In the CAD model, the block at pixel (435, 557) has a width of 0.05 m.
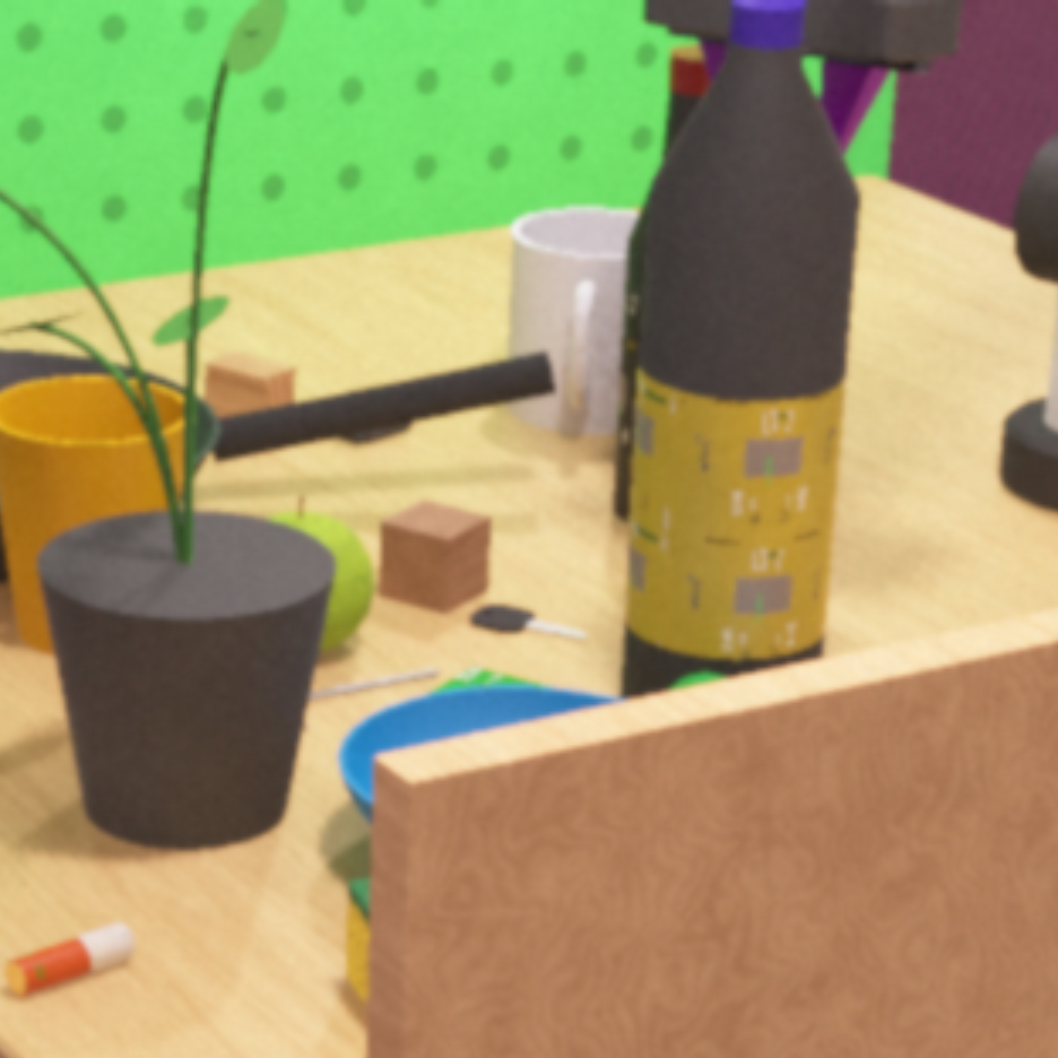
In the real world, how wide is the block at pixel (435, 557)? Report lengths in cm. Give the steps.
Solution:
Actual size ≈ 5.0 cm (as stated)
Answer: 5.0 cm
